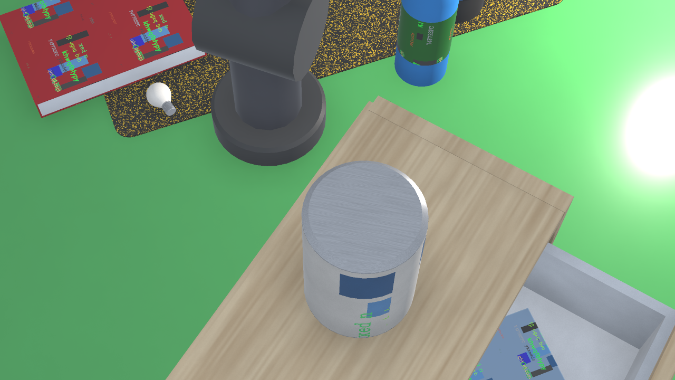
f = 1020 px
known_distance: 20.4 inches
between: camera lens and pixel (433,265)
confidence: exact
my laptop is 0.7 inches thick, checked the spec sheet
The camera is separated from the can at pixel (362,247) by 17 inches.
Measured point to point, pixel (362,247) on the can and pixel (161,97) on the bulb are 17.4 inches apart.
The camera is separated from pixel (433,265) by 20.4 inches.
